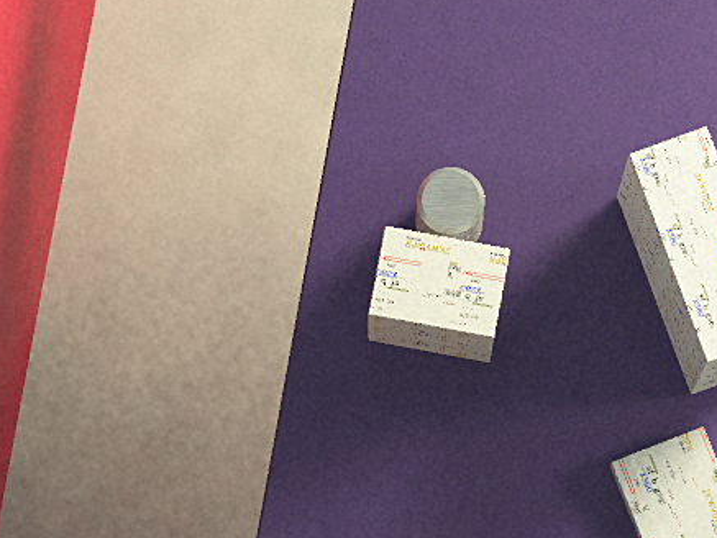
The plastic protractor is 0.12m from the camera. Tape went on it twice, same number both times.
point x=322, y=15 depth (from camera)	5.3m
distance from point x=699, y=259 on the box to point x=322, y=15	1.22m
